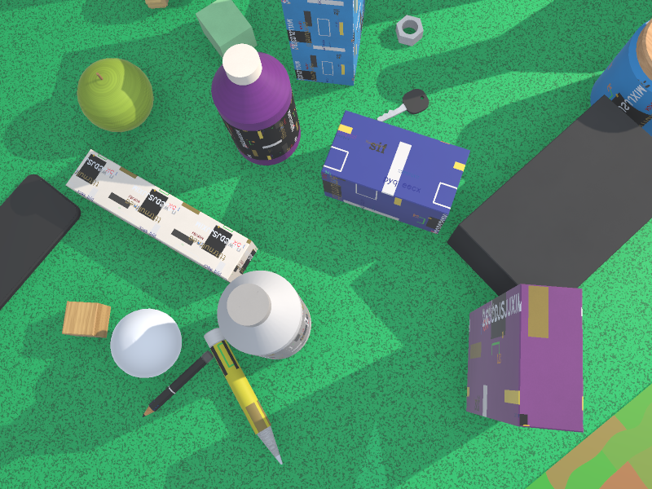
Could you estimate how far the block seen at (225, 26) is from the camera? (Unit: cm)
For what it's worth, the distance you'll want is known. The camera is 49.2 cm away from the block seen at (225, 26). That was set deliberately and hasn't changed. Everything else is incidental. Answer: 49.2 cm.
